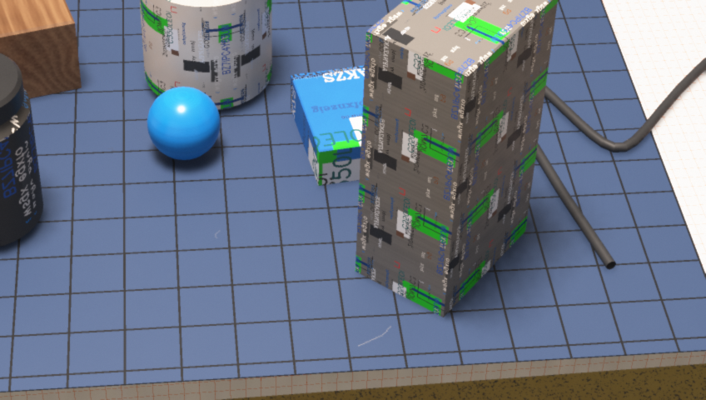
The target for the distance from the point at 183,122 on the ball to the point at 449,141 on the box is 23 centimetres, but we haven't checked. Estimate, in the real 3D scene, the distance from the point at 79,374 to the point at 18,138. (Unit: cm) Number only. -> 13
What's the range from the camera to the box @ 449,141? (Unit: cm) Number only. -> 79.8
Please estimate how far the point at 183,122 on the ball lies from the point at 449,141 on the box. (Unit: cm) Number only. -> 20.1
